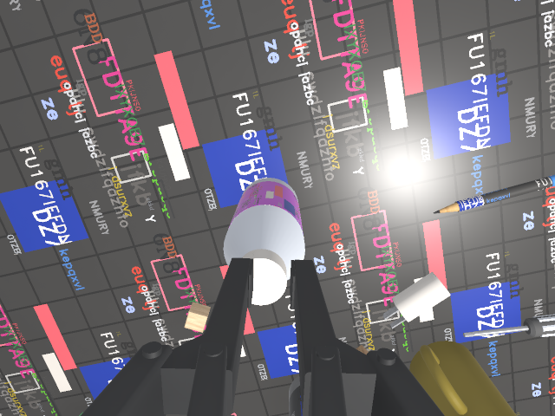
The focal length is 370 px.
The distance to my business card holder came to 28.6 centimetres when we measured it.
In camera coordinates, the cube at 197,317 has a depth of 37.1 centimetres.
